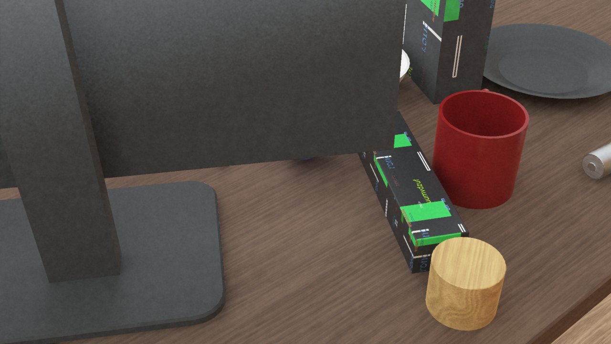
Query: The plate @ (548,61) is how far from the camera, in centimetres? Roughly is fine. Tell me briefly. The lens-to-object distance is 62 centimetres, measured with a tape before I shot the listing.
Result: No need to estimate: it's 62 centimetres.
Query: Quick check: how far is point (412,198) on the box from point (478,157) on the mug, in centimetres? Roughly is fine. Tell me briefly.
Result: I get 5 centimetres.
